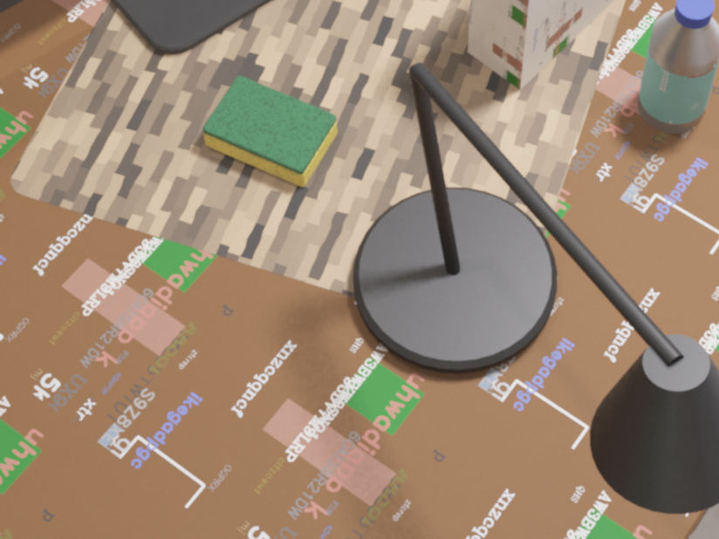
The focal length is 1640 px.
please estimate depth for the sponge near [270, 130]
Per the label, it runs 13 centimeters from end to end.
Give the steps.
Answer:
Physical size = 13.0 cm (given)
Edge pixels: (216, 107), (323, 153)
Size in the image = √((323 - 216)² + (153 - 107)²) = 116 px
Distance = focal length · physical size / size in the image = 1640 · 13.0 / 116 = 183.8 cm
